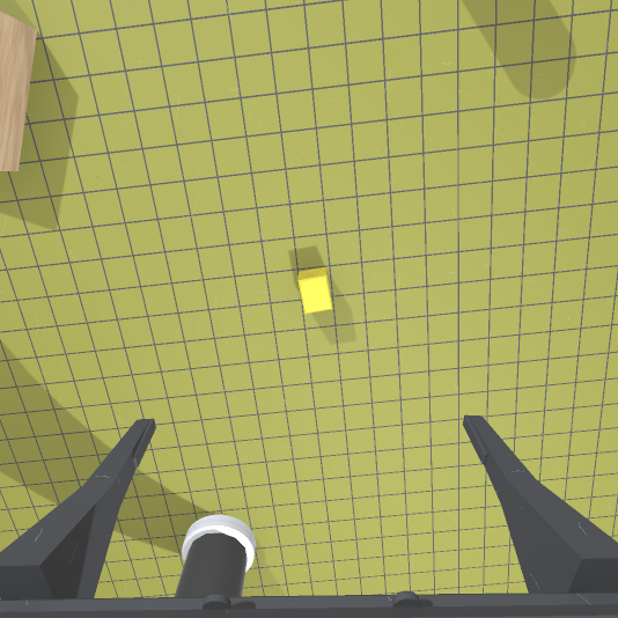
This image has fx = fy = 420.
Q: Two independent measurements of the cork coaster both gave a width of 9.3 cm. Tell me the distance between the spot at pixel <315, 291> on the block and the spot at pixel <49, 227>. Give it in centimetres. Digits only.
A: 27.2
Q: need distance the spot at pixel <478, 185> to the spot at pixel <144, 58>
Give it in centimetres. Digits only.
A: 32.9
